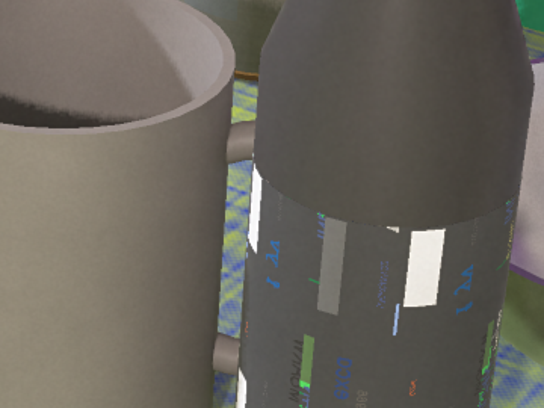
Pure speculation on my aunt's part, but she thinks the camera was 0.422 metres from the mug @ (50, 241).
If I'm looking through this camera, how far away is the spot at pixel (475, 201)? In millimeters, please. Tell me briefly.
About 481 mm from the camera.
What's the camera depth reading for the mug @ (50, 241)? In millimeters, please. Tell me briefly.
529 mm from the camera.
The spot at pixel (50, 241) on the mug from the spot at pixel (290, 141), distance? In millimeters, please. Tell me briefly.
Just about 78 mm.
